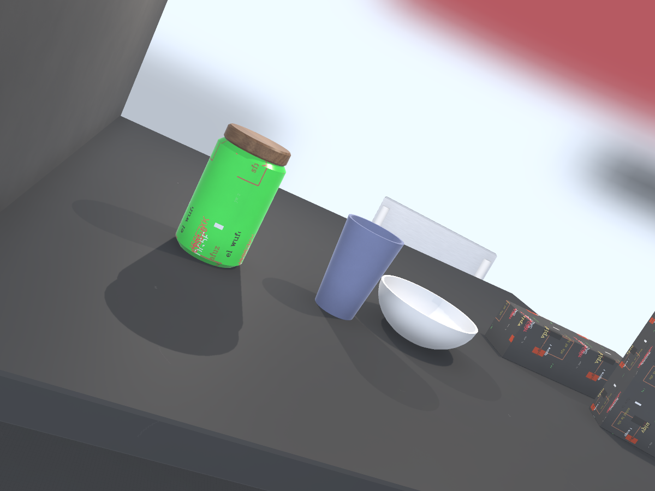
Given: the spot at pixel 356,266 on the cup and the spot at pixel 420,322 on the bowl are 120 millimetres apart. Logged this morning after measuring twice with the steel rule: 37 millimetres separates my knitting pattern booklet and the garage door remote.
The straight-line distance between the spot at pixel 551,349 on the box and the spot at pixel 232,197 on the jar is 628 millimetres.
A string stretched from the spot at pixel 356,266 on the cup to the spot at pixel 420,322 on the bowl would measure 120 millimetres.
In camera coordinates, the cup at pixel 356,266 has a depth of 727 millimetres.
